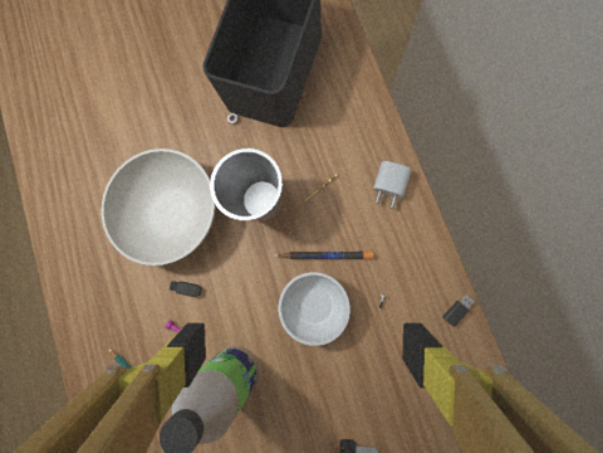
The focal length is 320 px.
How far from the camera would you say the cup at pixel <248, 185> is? Approximately 0.408 m.
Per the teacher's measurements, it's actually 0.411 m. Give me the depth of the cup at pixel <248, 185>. 0.411 m.
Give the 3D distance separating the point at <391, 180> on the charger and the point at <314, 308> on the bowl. Approximately 0.183 m.
